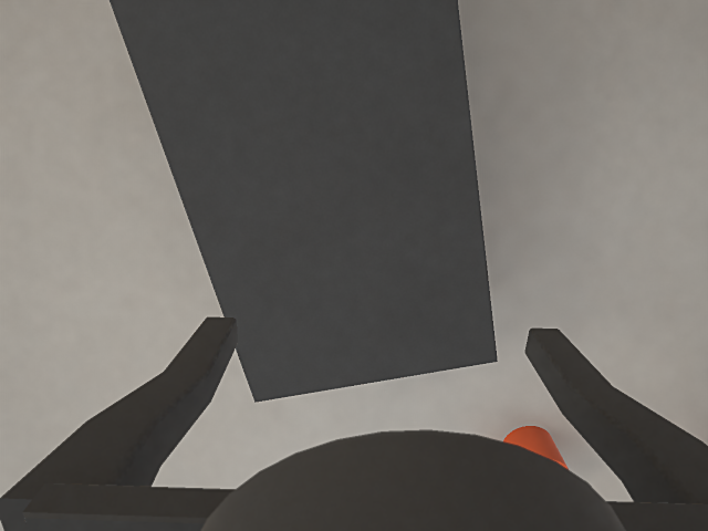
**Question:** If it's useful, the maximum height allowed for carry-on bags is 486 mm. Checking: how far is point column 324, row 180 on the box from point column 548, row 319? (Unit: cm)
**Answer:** 15.3

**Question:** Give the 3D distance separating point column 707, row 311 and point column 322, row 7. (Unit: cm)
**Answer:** 24.5

